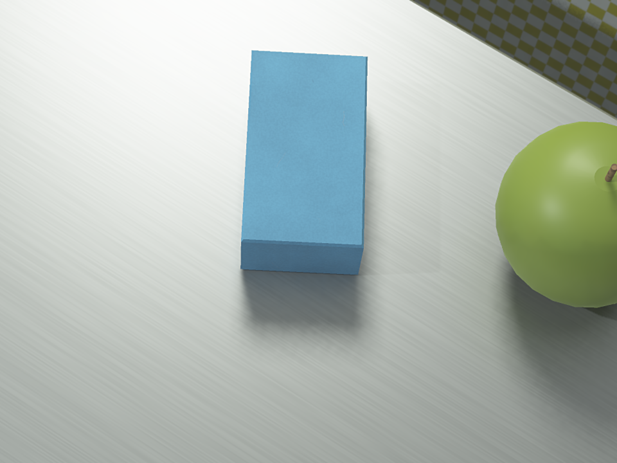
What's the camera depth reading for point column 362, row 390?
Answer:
About 57.2 cm
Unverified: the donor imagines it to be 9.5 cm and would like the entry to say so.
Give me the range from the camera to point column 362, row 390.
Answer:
About 57.2 cm
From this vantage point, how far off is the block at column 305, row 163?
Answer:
About 57.5 cm
